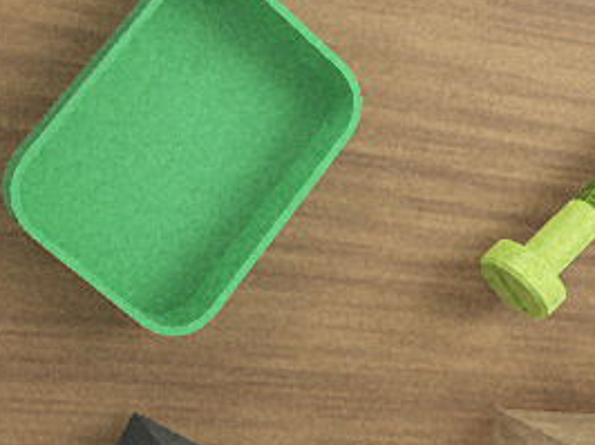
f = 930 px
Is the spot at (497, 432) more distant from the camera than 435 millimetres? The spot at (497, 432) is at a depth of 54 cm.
yep

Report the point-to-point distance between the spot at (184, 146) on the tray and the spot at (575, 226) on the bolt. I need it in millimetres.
209

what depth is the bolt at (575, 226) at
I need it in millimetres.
513

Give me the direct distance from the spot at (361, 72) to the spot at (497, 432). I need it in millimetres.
208

